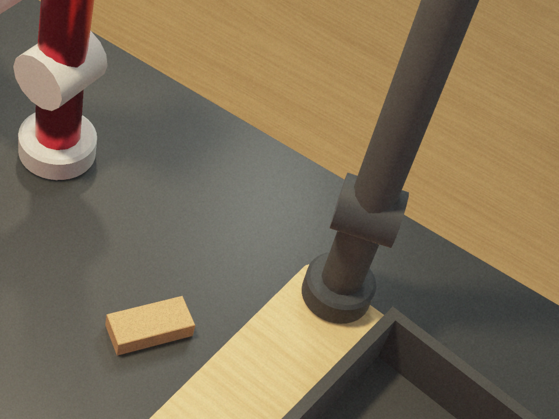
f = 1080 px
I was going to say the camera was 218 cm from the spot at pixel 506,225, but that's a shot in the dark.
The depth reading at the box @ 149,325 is 113 cm.
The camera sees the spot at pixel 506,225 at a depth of 258 cm.
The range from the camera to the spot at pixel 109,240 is 122 cm.
